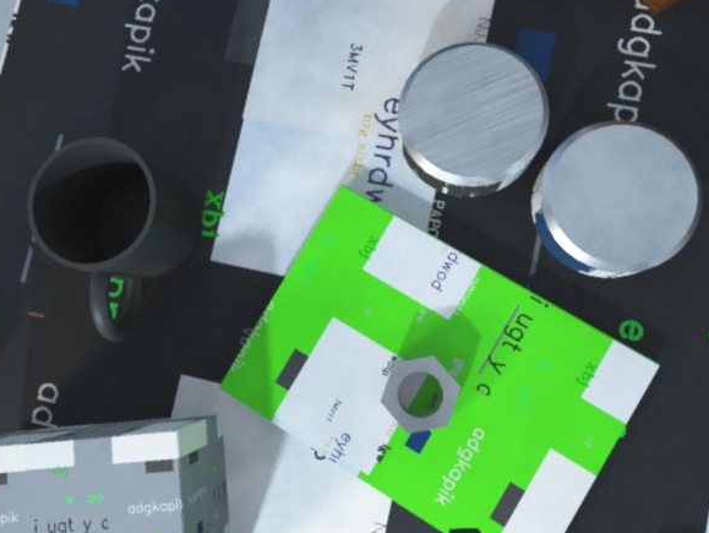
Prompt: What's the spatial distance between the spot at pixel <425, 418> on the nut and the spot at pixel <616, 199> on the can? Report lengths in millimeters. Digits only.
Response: 157

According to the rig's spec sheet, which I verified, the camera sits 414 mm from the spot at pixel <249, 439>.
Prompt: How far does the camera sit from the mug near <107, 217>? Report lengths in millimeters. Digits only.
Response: 435

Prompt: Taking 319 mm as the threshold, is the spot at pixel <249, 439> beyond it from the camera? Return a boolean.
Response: True

